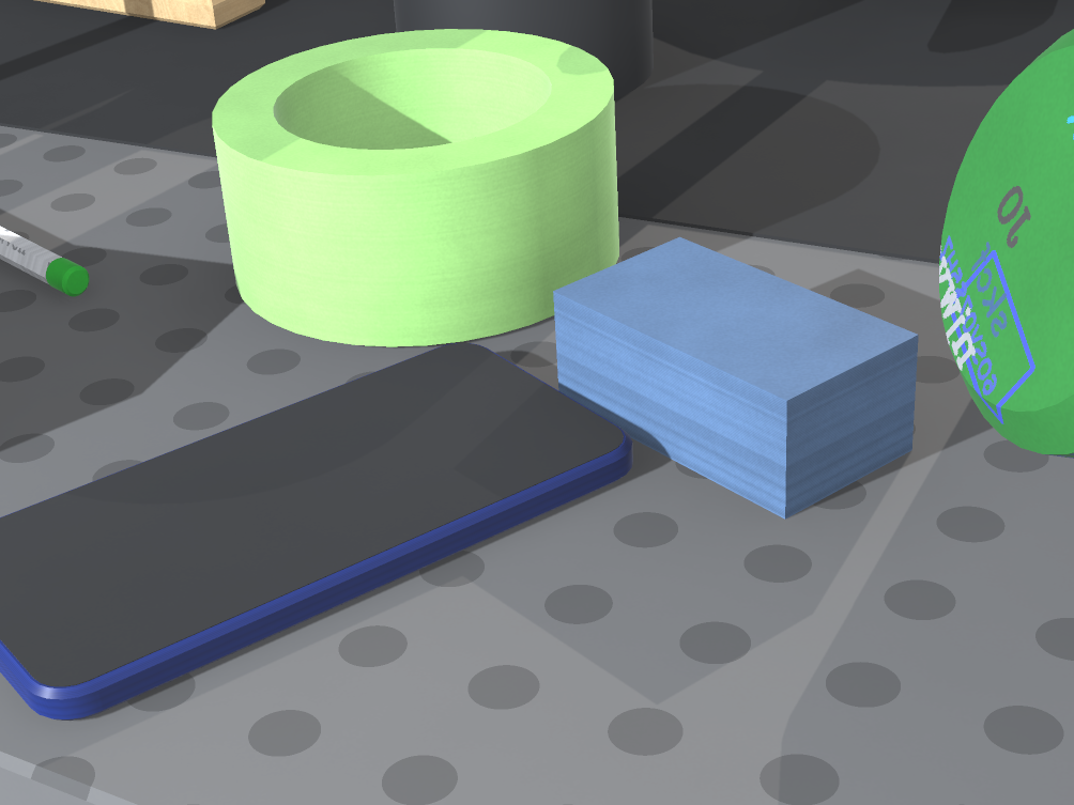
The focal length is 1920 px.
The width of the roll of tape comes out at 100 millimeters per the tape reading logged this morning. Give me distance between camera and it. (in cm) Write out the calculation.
Physical size ~ 10.0 cm, as given
Opposite edges: (225, 204), (616, 171)
Size in pixels = sqrt((616 - 225)**2 + (204 - 171)**2) = 392 px
Distance = focal length * physical size / size in pixels = 1920 * 10.0 / 392 = 49.0 cm
